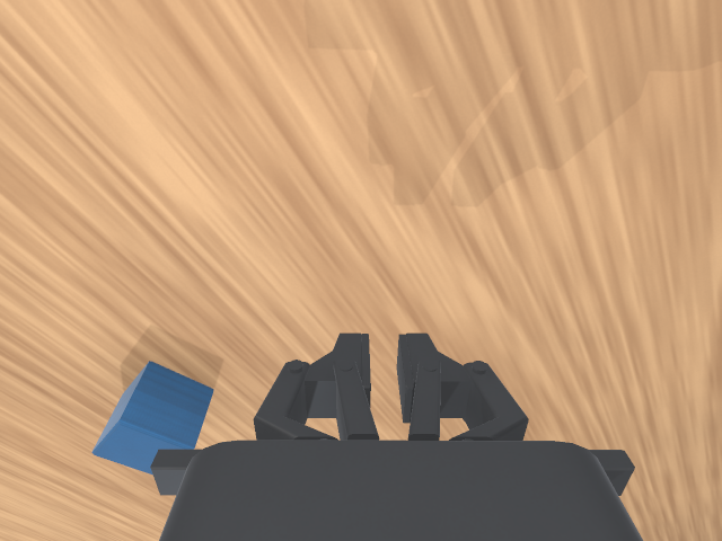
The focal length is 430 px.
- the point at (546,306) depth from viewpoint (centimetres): 20.2
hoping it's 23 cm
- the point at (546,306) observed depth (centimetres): 20.2
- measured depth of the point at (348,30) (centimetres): 13.3
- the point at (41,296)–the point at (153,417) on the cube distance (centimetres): 7.7
